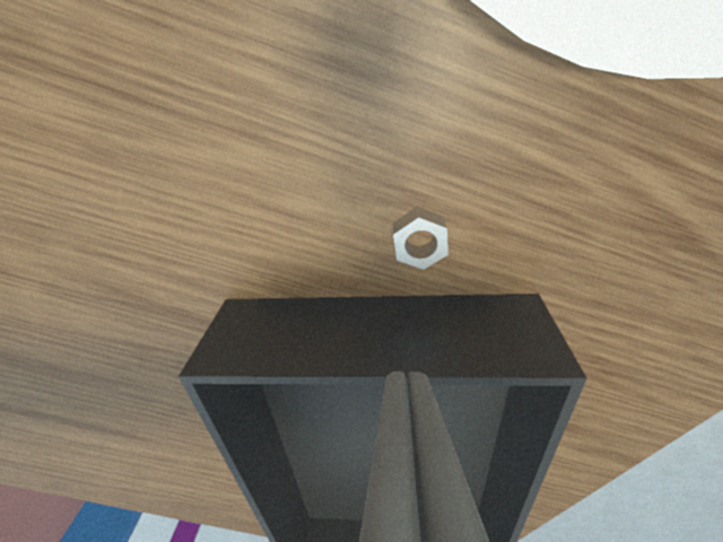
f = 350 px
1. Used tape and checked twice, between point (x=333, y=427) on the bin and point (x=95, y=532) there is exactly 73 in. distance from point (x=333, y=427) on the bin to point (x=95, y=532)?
73 in
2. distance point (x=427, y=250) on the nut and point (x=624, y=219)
About 3.2 in
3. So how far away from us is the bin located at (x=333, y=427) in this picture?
About 9.5 in
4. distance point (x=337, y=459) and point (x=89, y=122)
About 10 in
